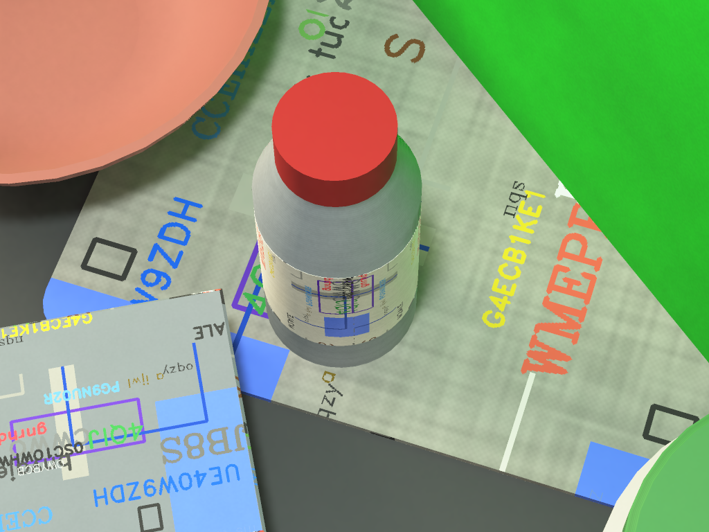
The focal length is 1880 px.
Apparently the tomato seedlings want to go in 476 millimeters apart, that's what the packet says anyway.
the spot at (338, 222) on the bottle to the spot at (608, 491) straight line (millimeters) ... 113
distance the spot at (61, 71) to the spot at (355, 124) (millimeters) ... 147
